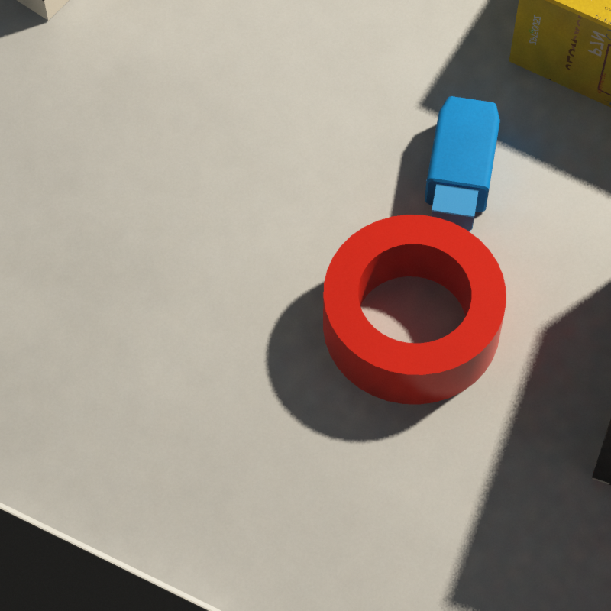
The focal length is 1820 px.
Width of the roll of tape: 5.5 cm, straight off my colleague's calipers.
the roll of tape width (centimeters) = 5.5
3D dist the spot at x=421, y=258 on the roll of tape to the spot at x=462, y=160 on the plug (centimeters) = 3.7
